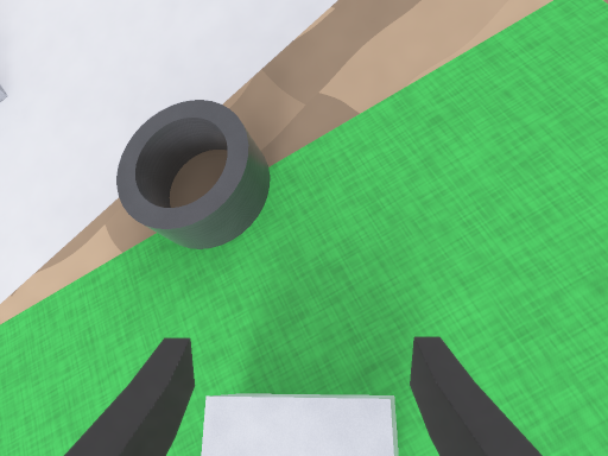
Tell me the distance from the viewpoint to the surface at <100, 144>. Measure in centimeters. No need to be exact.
roughly 141 centimeters
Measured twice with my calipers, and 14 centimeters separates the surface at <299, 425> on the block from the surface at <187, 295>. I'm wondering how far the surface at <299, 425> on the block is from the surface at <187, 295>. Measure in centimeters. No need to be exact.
14 centimeters
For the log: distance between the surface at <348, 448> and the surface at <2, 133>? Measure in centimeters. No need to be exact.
roughly 180 centimeters
